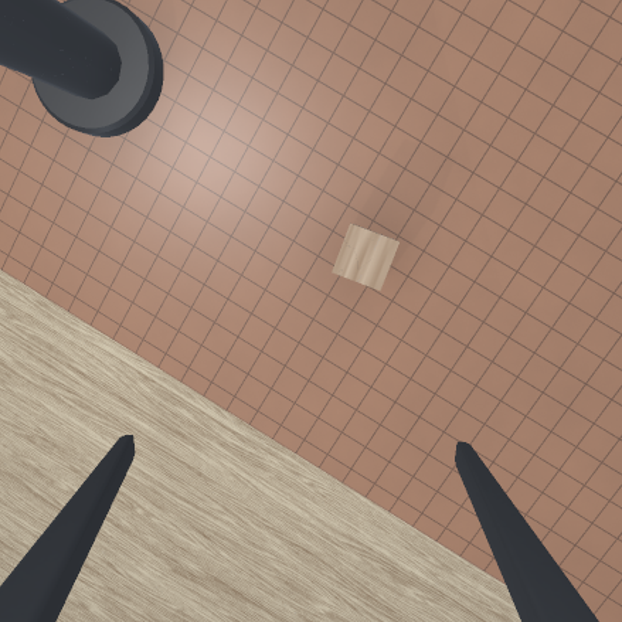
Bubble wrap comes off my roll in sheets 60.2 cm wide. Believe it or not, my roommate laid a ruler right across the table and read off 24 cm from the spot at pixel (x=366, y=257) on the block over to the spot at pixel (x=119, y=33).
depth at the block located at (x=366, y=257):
40.4 cm
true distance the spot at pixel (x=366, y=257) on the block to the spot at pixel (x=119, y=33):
24 cm
